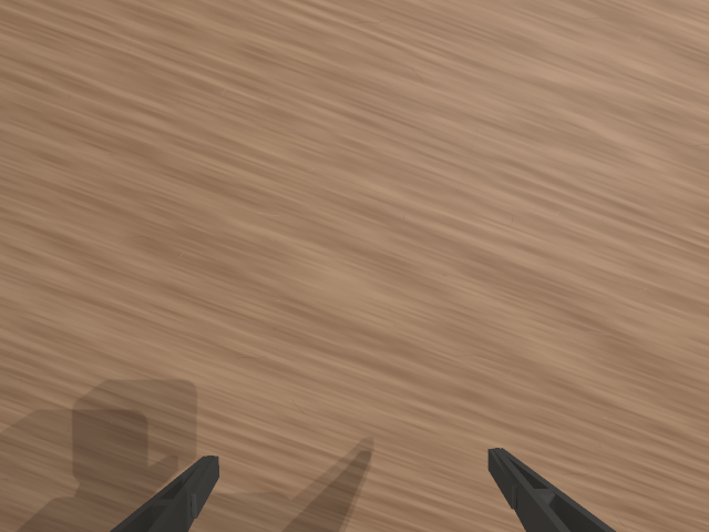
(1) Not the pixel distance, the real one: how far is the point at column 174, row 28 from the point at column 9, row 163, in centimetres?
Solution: 10.8
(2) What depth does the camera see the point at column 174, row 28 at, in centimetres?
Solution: 18.3
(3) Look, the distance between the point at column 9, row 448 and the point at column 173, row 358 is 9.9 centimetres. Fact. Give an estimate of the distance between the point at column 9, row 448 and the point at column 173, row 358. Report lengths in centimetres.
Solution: 9.9
